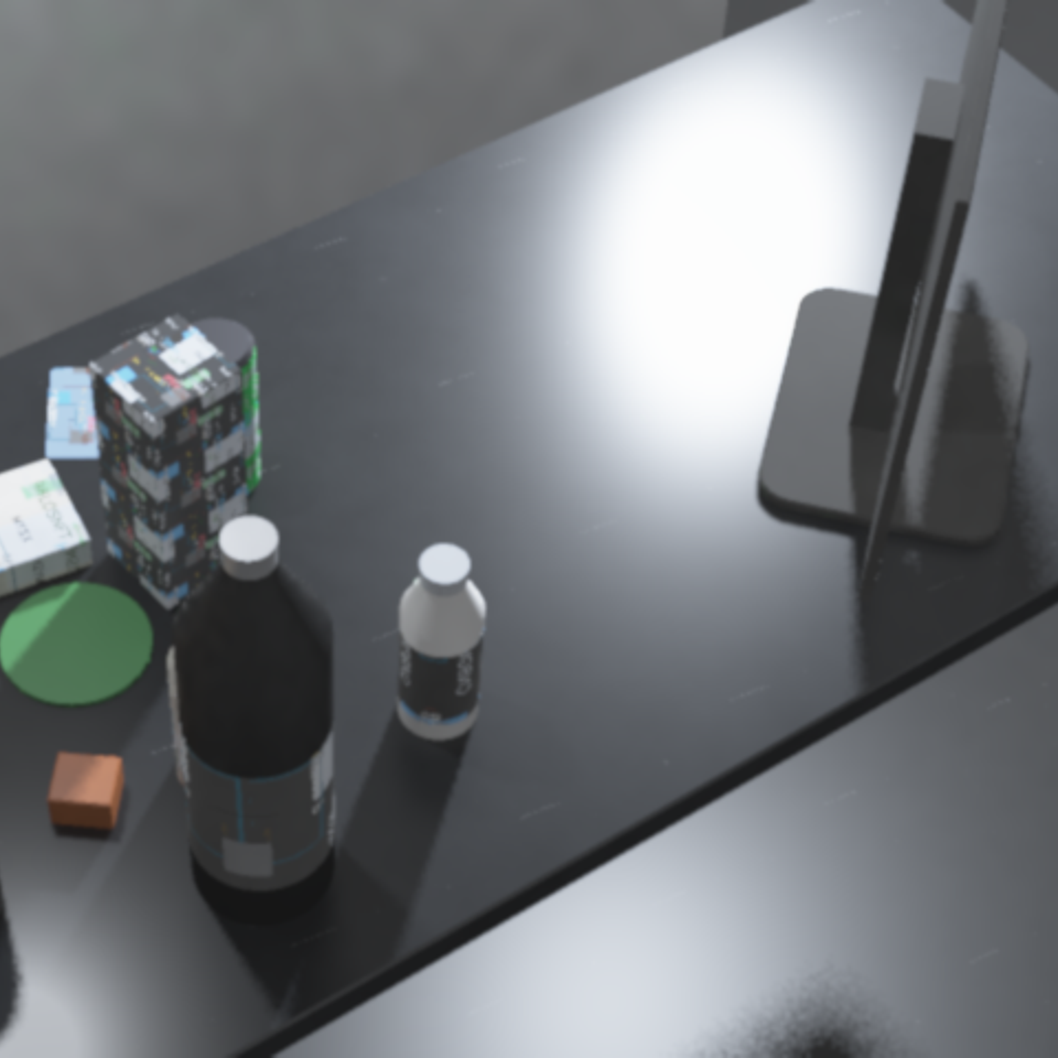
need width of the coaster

0.1 metres

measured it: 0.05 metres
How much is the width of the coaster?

0.05 metres

